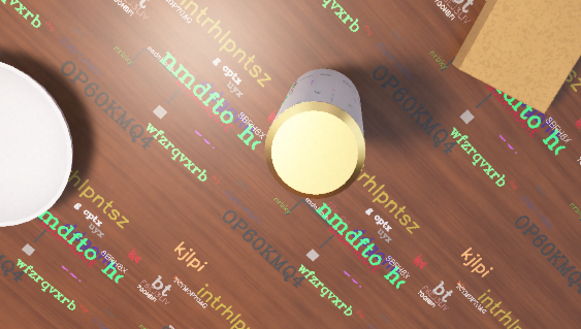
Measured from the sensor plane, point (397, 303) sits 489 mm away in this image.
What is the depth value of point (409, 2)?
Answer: Approx. 423 mm.
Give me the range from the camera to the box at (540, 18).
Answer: Approx. 389 mm.
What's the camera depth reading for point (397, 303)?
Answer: 489 mm.
